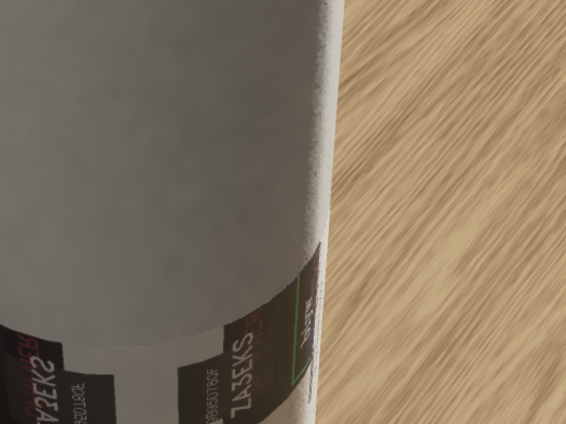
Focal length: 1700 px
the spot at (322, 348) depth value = 53.2 centimeters
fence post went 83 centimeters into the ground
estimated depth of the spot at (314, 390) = 38.8 centimeters
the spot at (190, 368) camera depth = 33.5 centimeters
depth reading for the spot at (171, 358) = 33.1 centimeters
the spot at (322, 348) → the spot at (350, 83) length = 12.9 centimeters
